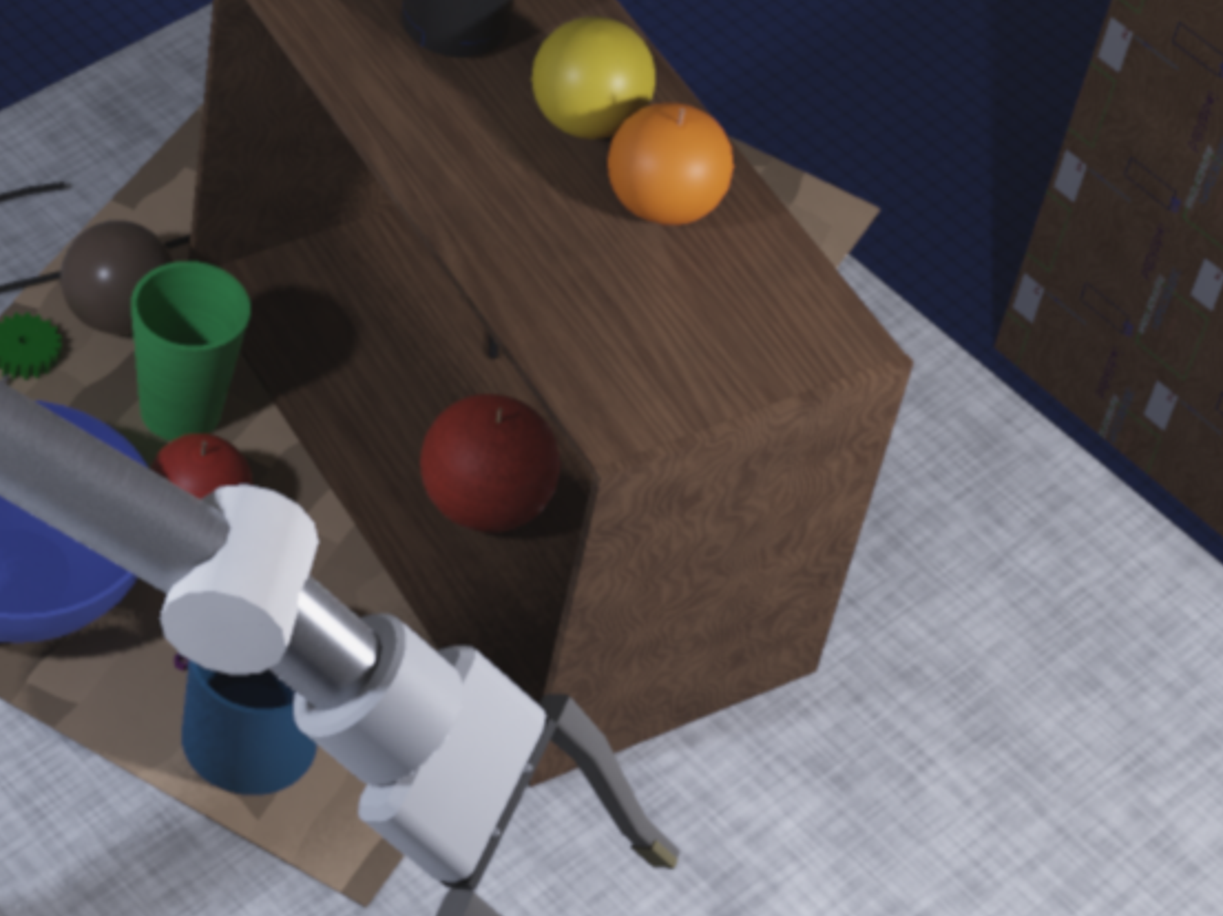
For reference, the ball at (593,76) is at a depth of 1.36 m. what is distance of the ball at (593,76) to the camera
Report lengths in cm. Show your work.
Distance from the camera = 136.0 cm, as given
There's nothing to calculate: the depth is 136.0 cm.
